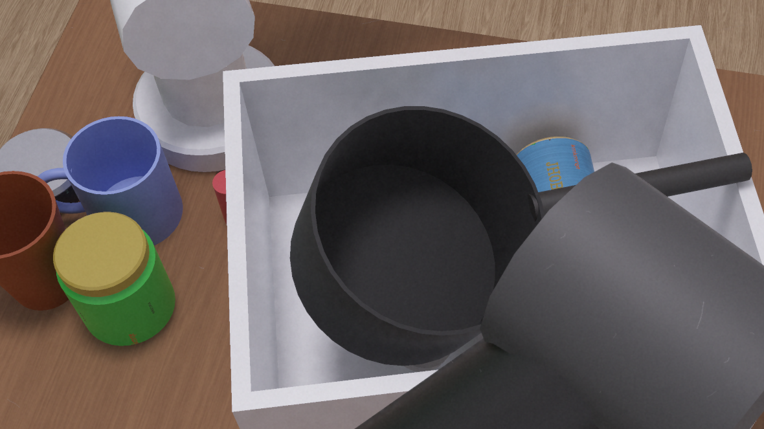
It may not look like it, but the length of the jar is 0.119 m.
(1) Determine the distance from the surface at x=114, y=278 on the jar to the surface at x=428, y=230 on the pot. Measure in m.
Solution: Measured point to point, the surface at x=114, y=278 on the jar and the surface at x=428, y=230 on the pot are 0.253 metres apart.
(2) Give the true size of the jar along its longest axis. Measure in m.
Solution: Along its longest axis, the jar measures 0.119 metres.
